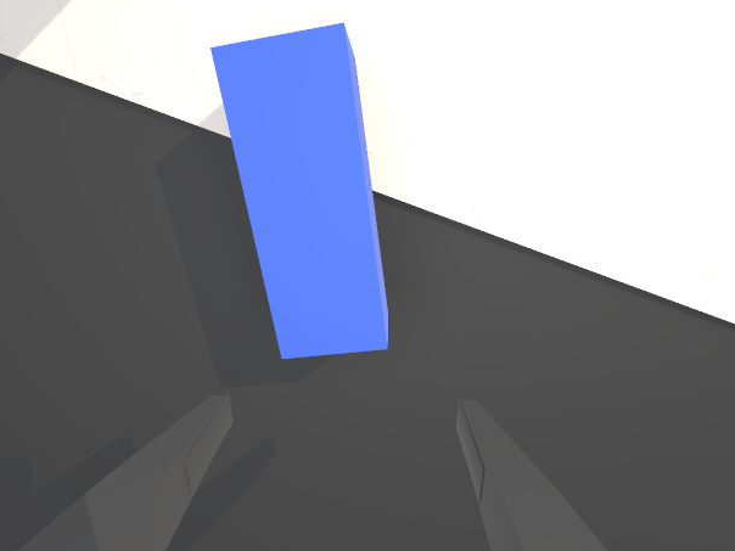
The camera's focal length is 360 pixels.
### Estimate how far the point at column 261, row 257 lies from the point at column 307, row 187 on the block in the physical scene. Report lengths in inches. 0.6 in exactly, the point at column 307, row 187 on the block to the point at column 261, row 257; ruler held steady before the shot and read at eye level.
0.6

